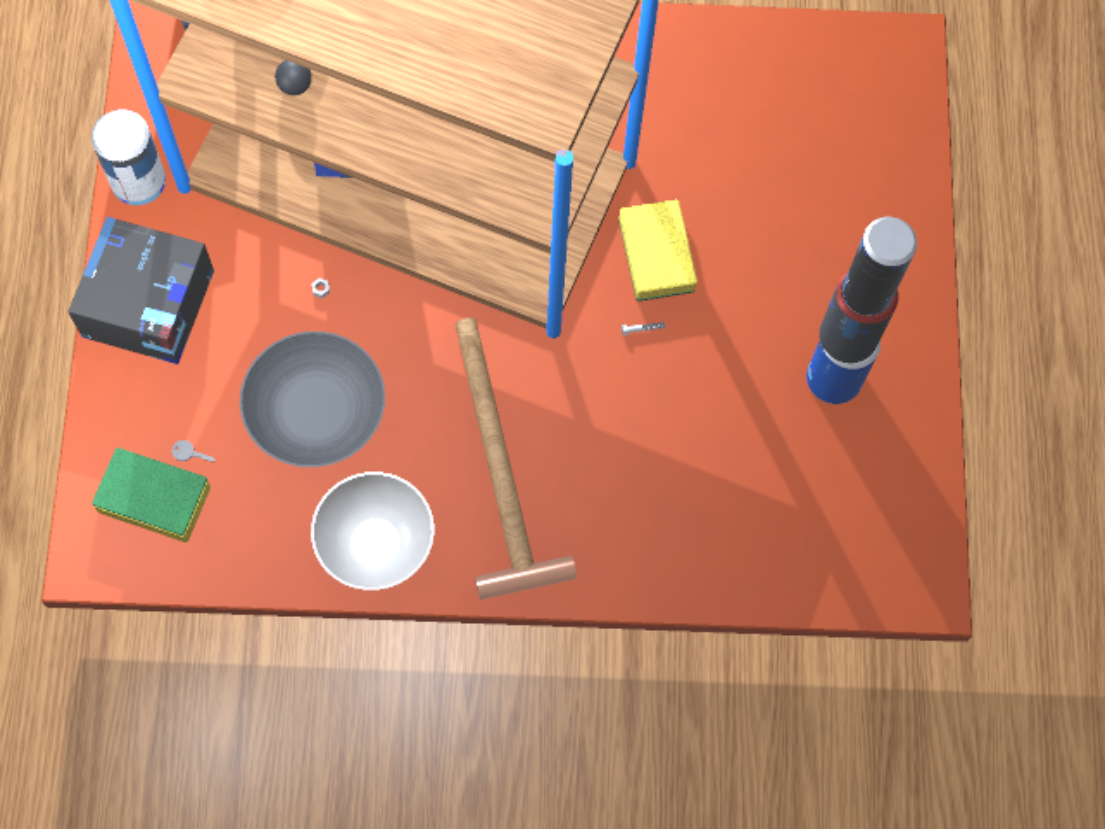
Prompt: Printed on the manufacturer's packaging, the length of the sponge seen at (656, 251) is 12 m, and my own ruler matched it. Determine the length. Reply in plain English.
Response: That 12 m doesn't fit this picture. I'd estimate 12 centimetres.

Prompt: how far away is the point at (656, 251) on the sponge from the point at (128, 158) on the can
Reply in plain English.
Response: Estimated: 62 centimetres.

